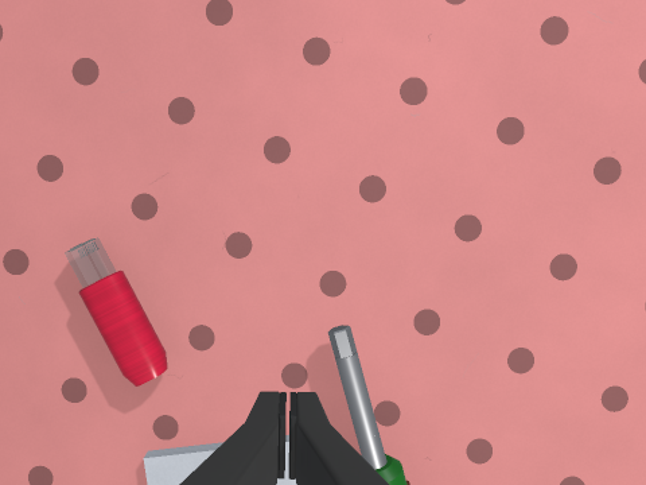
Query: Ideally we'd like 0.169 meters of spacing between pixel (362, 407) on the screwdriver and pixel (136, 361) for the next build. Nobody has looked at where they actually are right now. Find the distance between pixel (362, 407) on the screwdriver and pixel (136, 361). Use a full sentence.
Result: The segment joining pixel (362, 407) on the screwdriver and pixel (136, 361) has a length of 0.084 meters.
